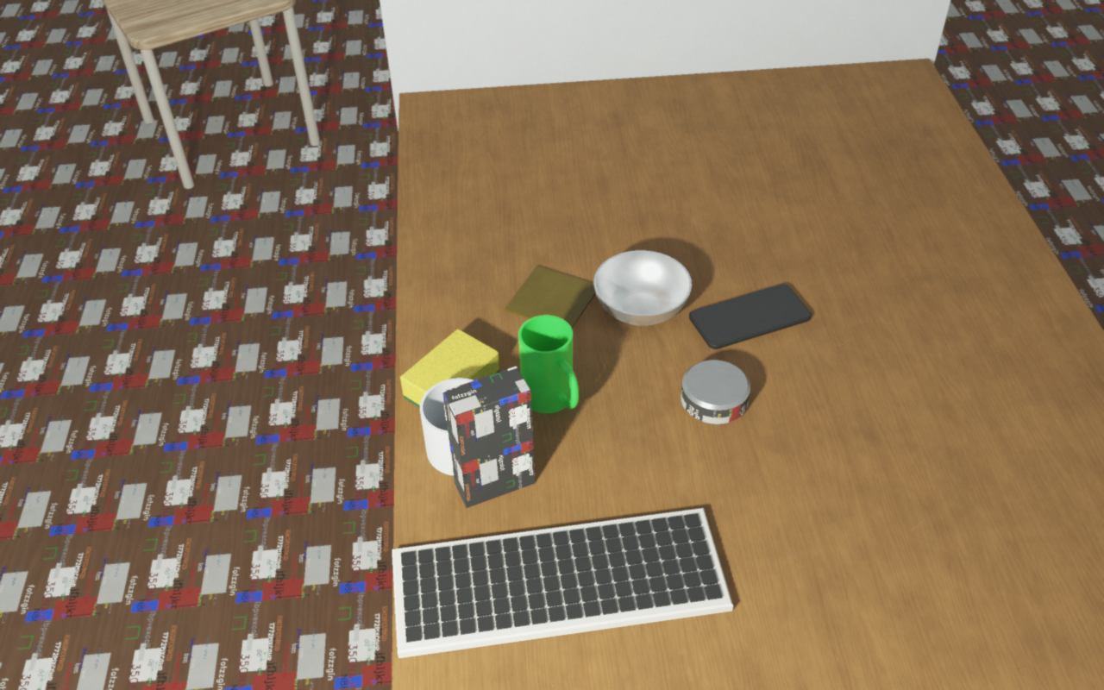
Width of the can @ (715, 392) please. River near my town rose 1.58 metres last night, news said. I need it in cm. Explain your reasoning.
Distance from the camera ≈ 135.3 cm
Endpoints: (681, 387), (749, 397)
Apparent size = √((749 - 681)² + (397 - 387)²) = 69 px
Focal length ≈ 1090 px
Actual size = distance from the camera · apparent size / focal length = 135.3 · 69 / 1090 = 8.6 cm
